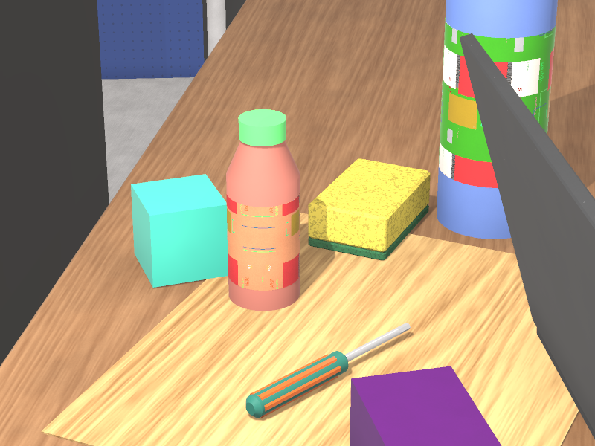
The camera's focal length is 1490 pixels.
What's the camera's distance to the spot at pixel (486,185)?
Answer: 1046 mm
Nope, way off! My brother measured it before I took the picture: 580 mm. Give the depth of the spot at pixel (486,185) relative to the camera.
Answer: 580 mm
